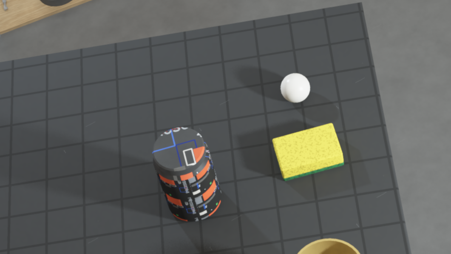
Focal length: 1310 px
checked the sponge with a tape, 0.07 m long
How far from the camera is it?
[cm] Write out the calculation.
Actual size = 7.0 cm (from the question)
Edge pixels: (277, 160), (338, 143)
Size in the image = sqrt((338 - 277)**2 + (160 - 143)**2) = 63 px
Depth = focal length * actual size / size in the image = 1310 * 7.0 / 63 = 145.6 cm
